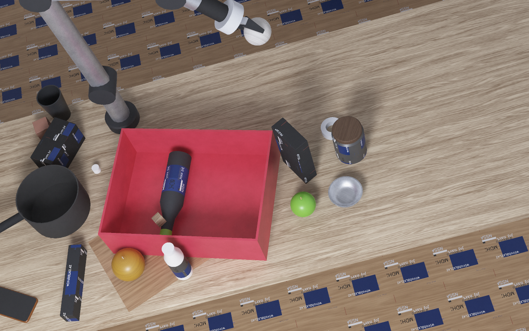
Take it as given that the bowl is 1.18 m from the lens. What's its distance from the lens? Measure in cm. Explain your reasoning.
Depth ≈ 118.0 cm (given)
Answer: 118.0 cm
